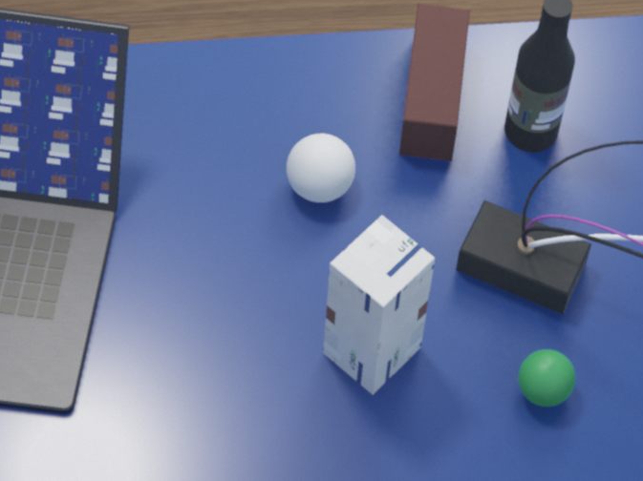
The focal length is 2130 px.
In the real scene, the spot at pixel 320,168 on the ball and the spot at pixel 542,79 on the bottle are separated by 25cm, point to point.
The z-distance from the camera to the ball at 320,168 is 218cm.
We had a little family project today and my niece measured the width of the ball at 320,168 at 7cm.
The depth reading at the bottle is 219cm.
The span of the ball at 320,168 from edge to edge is 7cm.
